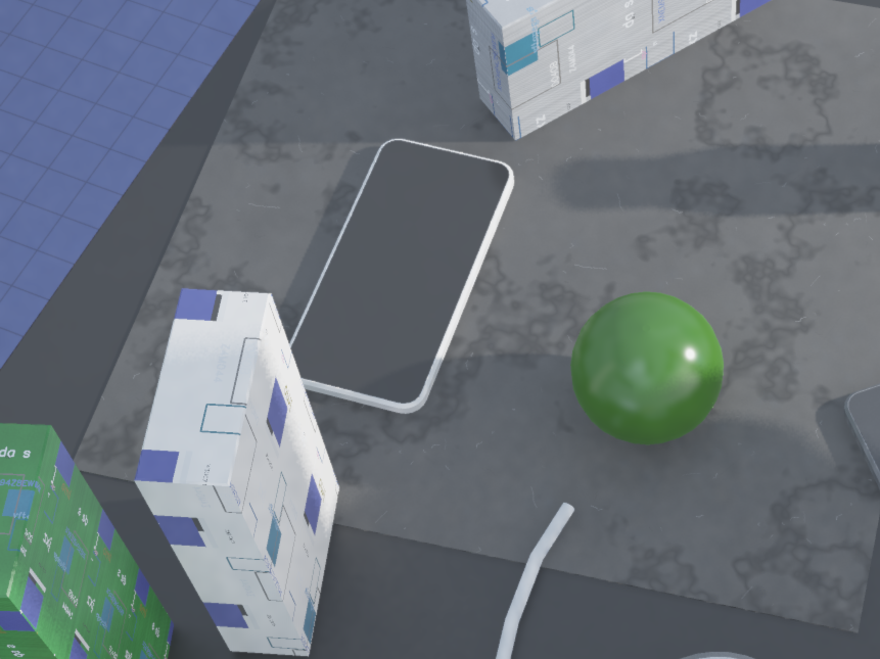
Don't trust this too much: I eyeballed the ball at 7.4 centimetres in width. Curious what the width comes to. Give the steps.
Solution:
Depth ≈ 84.8 cm
Edges: (579, 334), (715, 402)
Span in the image = √((715 - 579)² + (402 - 334)²) = 152 px
Focal length ≈ 1800 px
Actual span = depth · span in the image / focal length = 84.8 · 152 / 1800 = 7.2 cm
